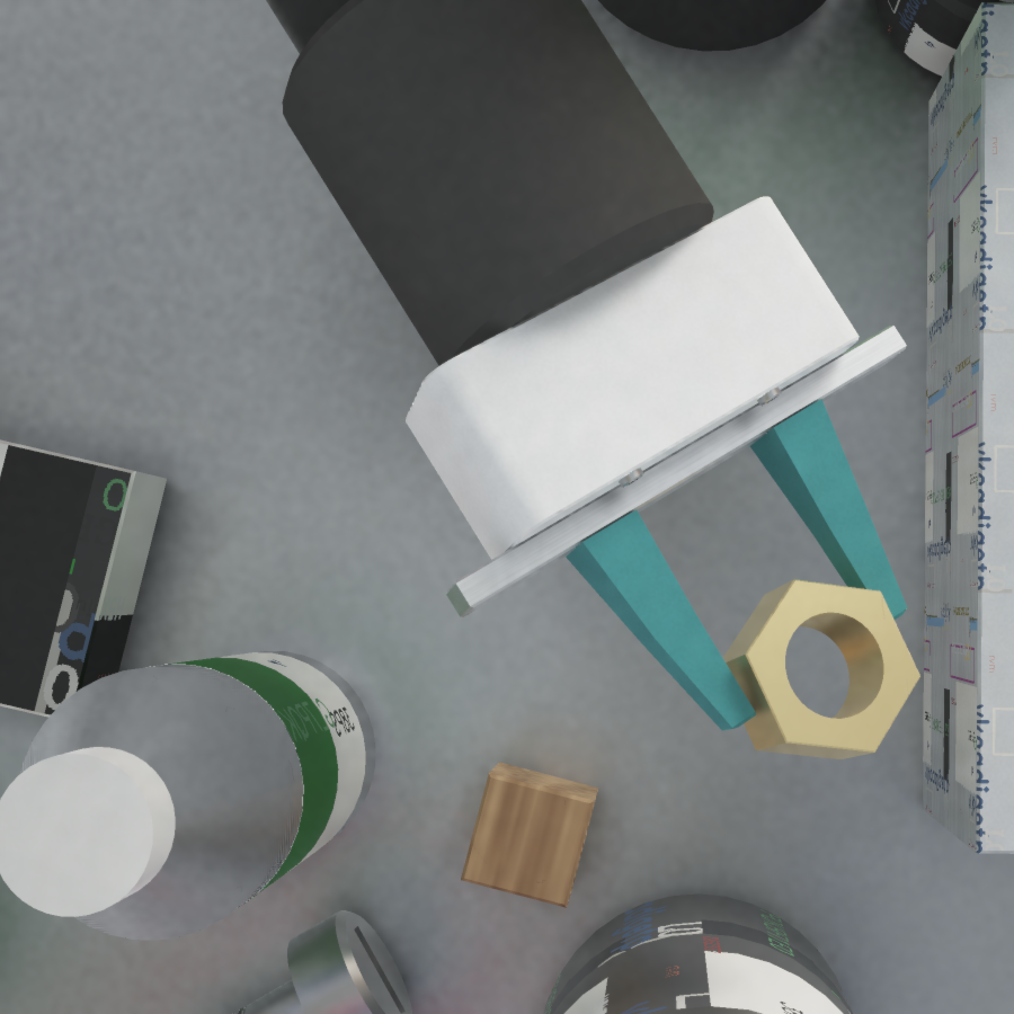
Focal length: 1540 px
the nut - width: 1.5 inches.
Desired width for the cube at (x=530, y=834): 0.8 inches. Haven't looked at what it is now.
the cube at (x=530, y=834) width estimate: 1.1 inches.
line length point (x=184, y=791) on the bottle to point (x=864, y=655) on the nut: 5.5 inches.
